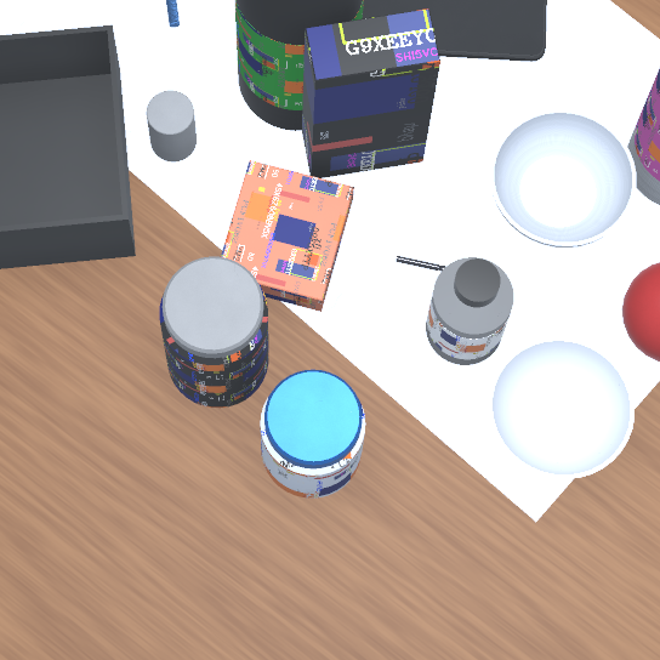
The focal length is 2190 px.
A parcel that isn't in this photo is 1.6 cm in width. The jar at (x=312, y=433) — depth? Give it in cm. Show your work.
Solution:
Actual size ≈ 6.7 cm
Edge pixels: (261, 434), (364, 434)
Size in pixels = 364 - 261 = 103 px
Distance = focal length * actual size / size in pixels = 2190 * 6.7 / 103 = 142.5 cm
